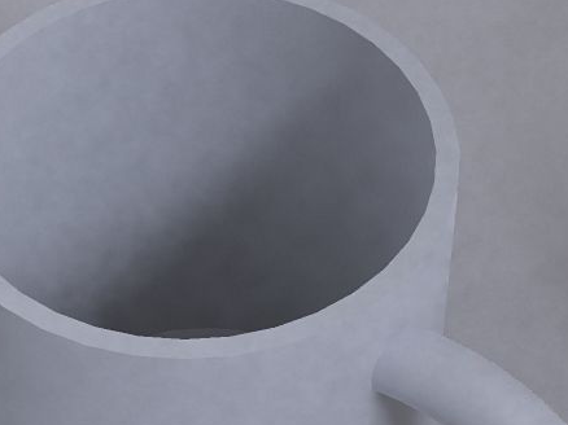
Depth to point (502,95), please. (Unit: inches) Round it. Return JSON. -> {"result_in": 15}
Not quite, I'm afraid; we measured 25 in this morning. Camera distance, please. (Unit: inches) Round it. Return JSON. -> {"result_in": 25}
